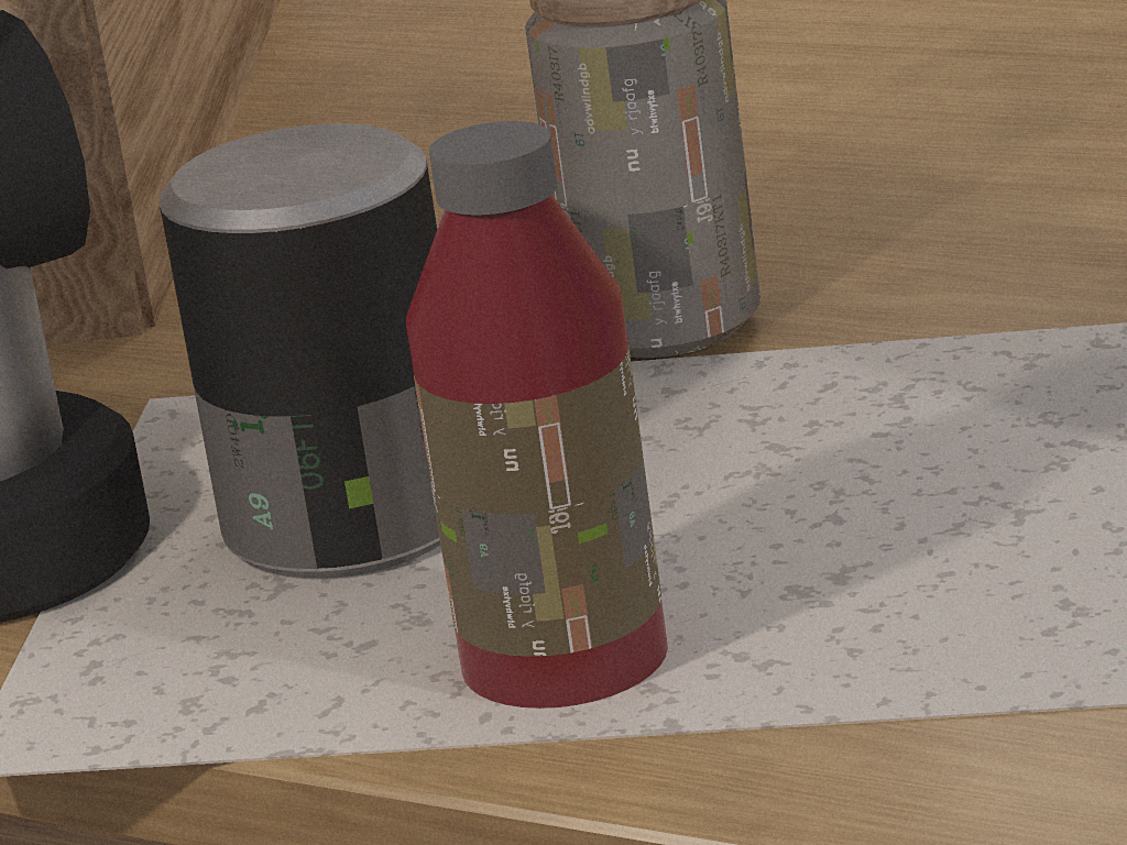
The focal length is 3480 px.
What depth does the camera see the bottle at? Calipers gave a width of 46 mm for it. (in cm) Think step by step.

Actual size ≈ 4.6 cm (given)
Opposite edges: (423, 429), (635, 399)
Size in the image = sqrt((635 - 423)^2 + (429 - 399)^2) = 214 px
Distance from the camera = focal length * actual size / size in the image = 3480 * 4.6 / 214 = 74.8 cm
